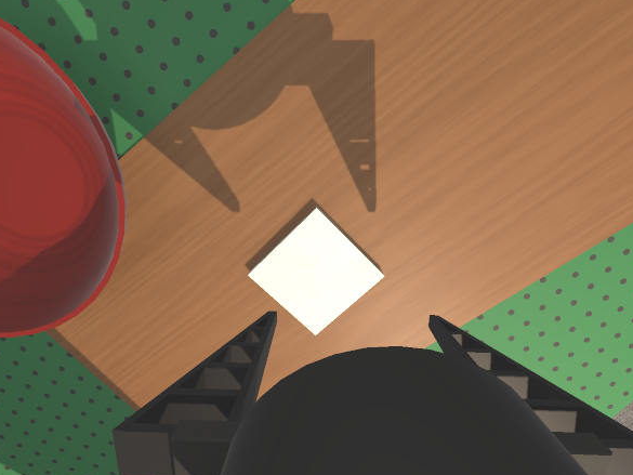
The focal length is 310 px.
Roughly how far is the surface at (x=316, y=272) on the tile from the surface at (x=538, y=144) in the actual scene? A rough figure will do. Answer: 15 cm
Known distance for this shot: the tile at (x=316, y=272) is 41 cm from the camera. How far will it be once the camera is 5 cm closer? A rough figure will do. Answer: 36 cm
